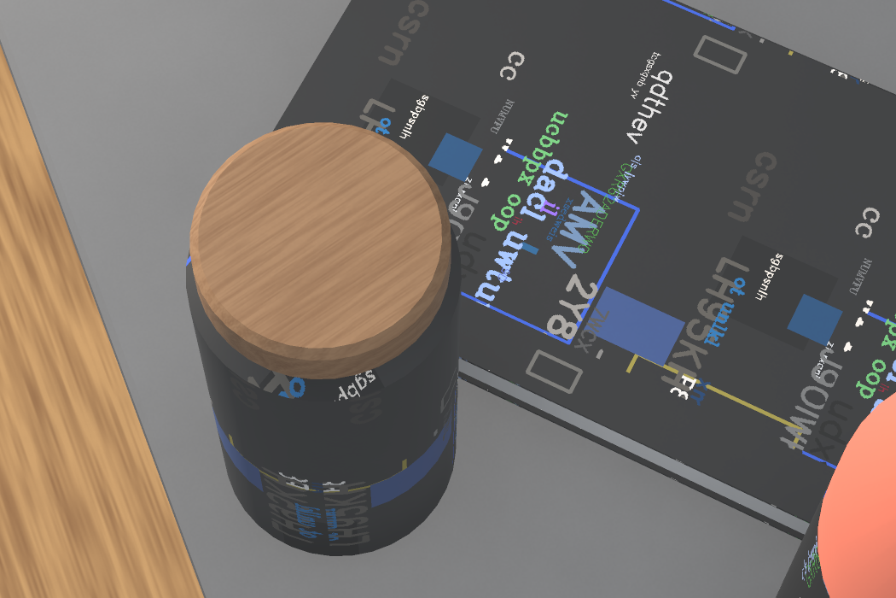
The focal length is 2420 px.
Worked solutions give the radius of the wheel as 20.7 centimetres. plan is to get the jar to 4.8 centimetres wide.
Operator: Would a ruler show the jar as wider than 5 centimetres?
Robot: Yes
